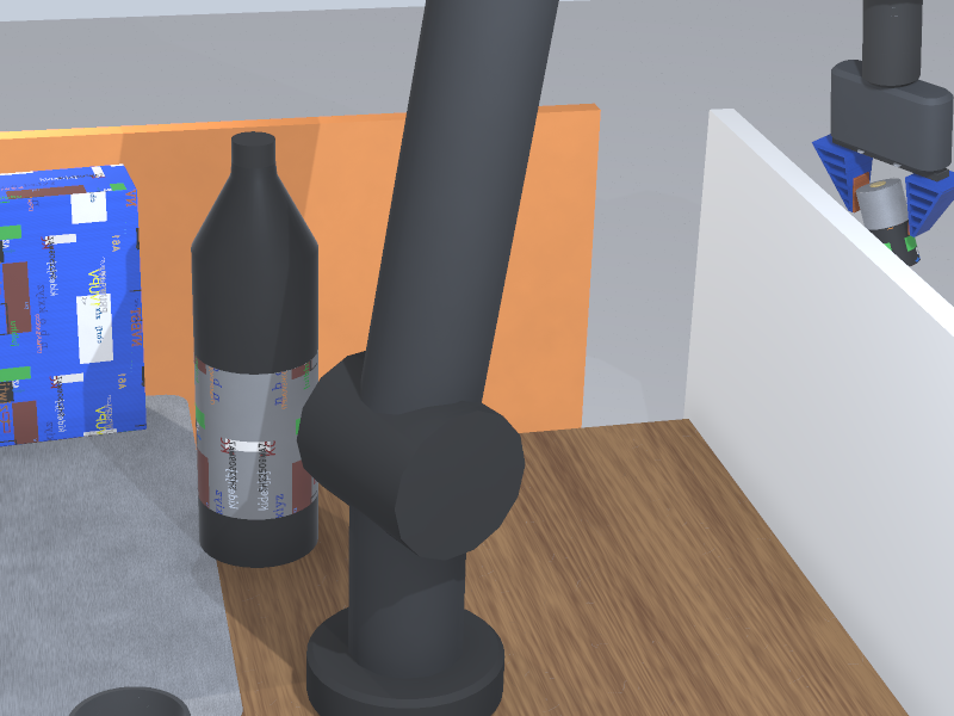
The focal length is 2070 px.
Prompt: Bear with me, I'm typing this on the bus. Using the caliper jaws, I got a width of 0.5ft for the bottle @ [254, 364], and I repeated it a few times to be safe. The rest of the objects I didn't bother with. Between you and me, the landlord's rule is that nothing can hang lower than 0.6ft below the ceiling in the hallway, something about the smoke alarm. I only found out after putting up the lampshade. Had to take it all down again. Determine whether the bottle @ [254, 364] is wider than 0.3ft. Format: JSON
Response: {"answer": true}

